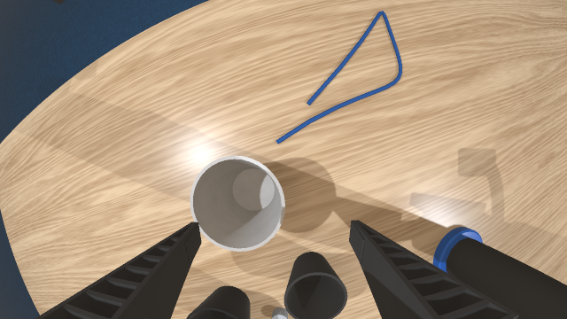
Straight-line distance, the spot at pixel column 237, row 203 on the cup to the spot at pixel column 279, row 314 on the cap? ~16.4 cm.
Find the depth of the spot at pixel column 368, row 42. ~30.9 cm.
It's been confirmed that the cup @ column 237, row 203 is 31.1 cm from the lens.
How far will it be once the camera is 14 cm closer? 17.1 cm.
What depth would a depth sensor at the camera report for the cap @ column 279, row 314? ~29.8 cm.
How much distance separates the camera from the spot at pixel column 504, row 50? ~29.9 cm.
